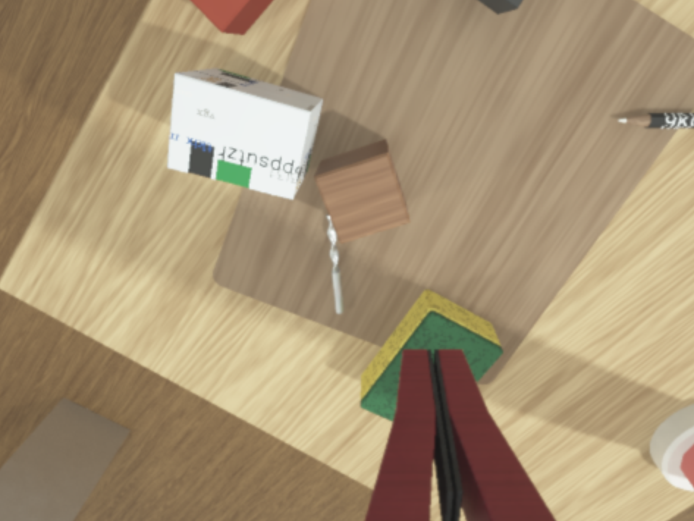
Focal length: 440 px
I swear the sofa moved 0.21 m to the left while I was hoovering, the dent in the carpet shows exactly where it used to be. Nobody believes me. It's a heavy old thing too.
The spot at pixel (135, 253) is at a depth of 0.33 m.
